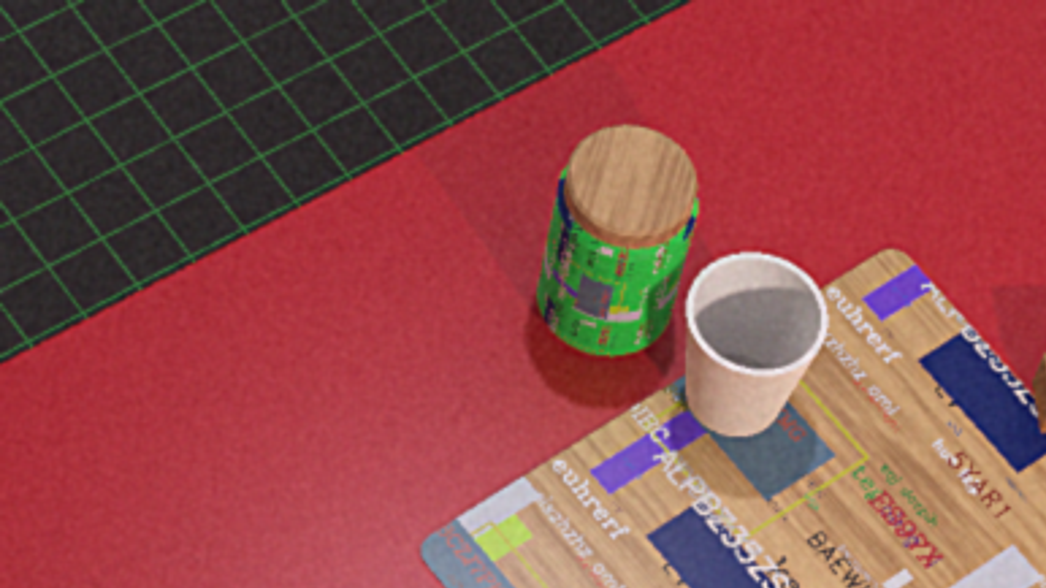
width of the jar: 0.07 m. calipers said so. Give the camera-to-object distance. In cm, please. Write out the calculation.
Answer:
Physical size = 7.0 cm (given)
Edges: (551, 223), (685, 257)
Size in the image = √((685 − 551)² + (257 − 223)²) = 138 px
Focal length ≈ 4130 px
Distance from the camera = focal length × physical size / size in the image = 4130 × 7.0 / 138 = 209.5 cm
